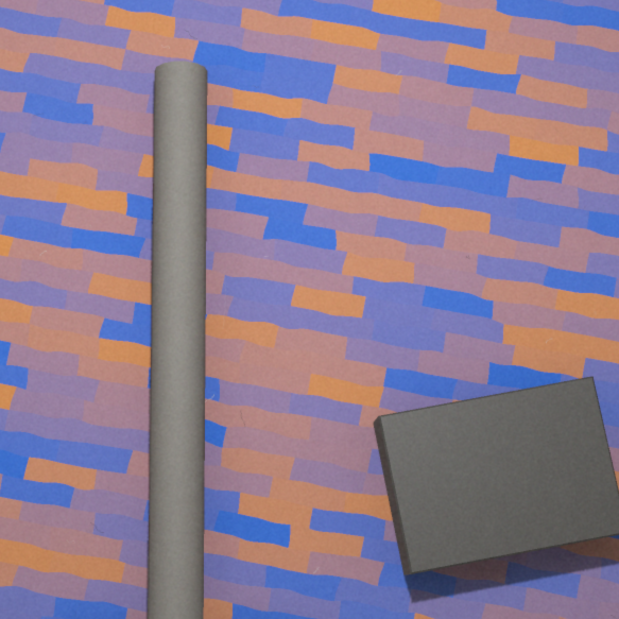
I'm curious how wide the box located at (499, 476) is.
Roughly 70 millimetres
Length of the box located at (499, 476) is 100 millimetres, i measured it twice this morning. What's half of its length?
50 millimetres
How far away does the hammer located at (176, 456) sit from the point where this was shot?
Roughly 625 millimetres
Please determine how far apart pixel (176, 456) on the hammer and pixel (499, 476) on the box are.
Roughly 143 millimetres
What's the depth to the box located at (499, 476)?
Roughly 622 millimetres
